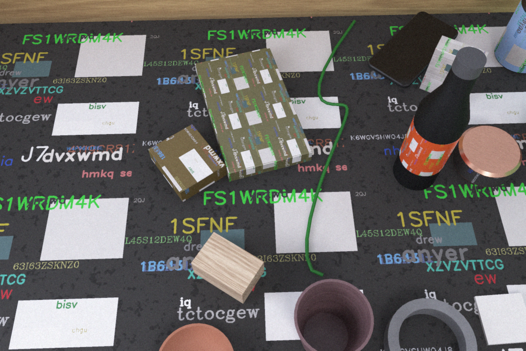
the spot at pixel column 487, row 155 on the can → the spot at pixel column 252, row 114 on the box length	0.327 m
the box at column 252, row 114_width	0.121 m
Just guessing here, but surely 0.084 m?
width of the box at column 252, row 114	0.121 m
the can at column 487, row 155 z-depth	0.704 m
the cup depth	0.628 m
